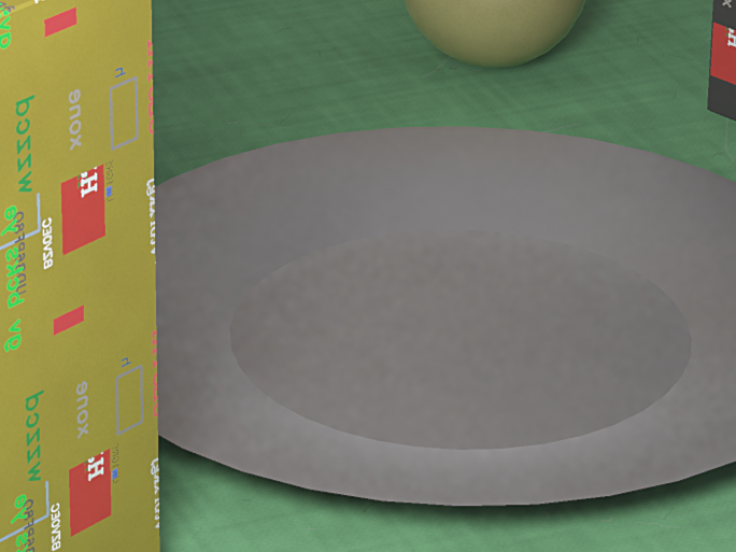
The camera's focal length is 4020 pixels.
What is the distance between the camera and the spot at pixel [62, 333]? 1047 millimeters
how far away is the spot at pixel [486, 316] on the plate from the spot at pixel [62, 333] 228 millimeters
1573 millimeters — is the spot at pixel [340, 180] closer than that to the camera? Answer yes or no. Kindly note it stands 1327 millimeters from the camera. Yes
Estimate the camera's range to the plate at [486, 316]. 1260 millimeters
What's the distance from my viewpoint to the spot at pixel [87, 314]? 1067 millimeters
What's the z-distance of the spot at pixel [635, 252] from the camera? 1296 millimeters
